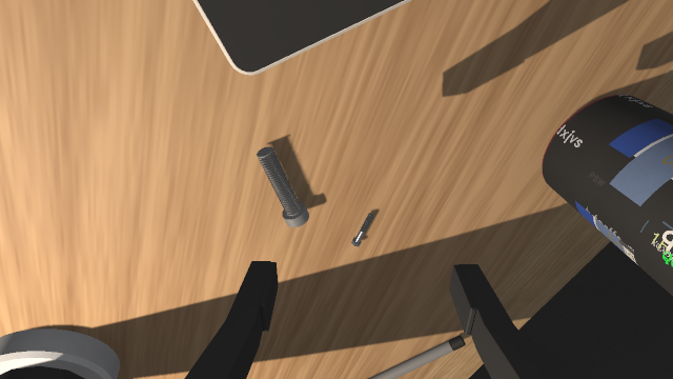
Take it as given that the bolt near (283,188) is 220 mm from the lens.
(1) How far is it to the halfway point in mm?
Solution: 110 mm.
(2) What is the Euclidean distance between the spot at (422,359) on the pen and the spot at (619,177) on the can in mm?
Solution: 255 mm.
